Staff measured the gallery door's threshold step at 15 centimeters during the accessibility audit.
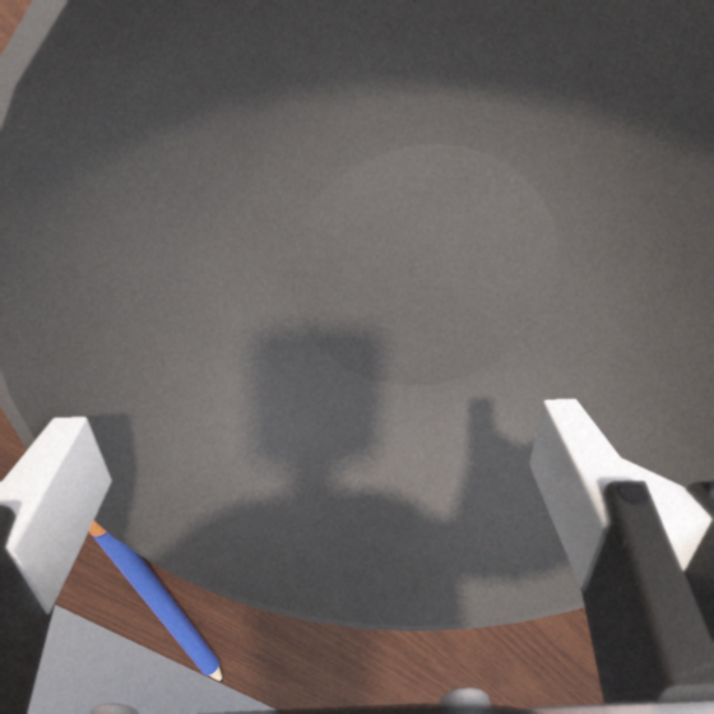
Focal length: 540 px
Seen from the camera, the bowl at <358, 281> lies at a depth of 14.8 centimeters.
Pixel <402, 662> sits 28.6 centimeters from the camera.
